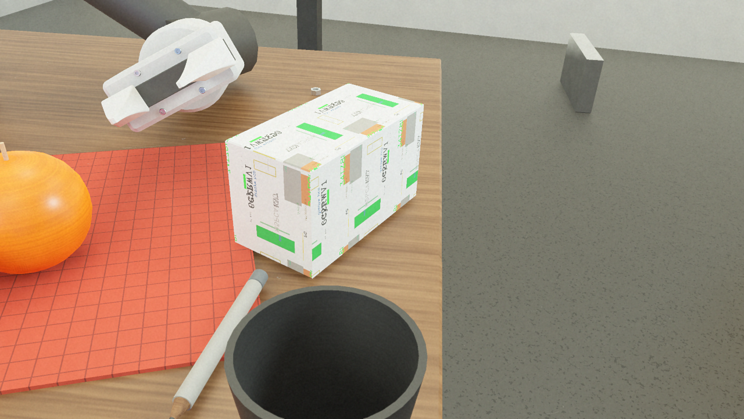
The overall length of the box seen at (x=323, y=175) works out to 14.1 cm.
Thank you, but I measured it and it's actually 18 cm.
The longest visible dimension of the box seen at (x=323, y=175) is 18 cm.
